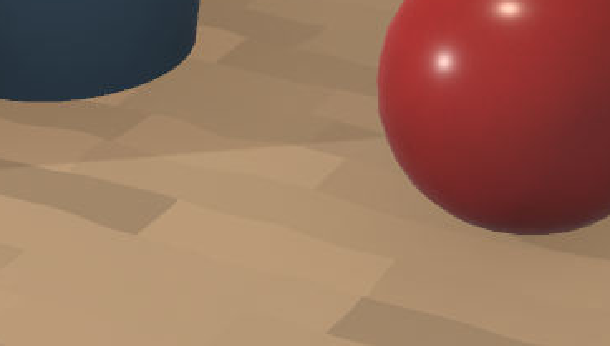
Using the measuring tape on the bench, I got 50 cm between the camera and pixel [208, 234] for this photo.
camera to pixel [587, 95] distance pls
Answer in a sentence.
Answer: That's 45.1 cm.
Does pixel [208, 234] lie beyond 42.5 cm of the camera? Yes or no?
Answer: yes
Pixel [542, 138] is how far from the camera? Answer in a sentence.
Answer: The depth is 45.2 cm.
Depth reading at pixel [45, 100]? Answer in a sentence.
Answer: The depth is 56.8 cm.
